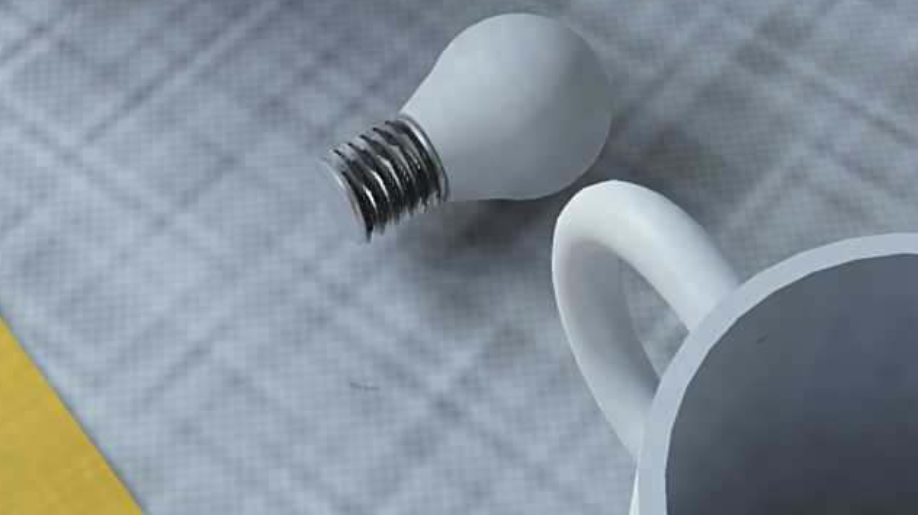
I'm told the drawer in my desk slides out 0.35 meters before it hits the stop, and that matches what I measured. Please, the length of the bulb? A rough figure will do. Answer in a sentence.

Along its longest axis, the bulb measures 0.05 meters.

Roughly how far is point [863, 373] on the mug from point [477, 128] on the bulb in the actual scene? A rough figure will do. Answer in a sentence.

A straight line from point [863, 373] on the mug to point [477, 128] on the bulb would be 0.08 meters long.

